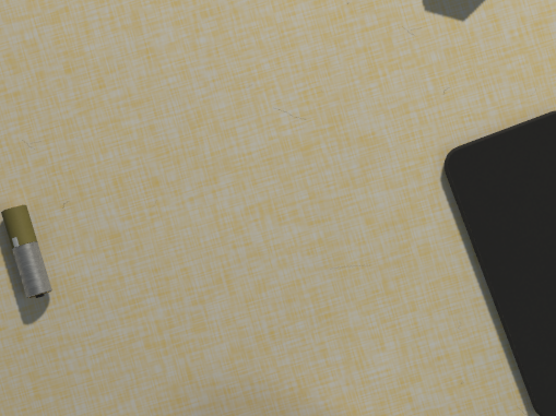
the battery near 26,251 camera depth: 870 mm
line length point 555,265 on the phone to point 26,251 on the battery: 290 mm
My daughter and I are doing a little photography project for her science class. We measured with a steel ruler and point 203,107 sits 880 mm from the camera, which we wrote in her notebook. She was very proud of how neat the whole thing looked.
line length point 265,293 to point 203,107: 109 mm
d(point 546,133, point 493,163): 34 mm
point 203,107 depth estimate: 880 mm
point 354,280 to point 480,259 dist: 71 mm
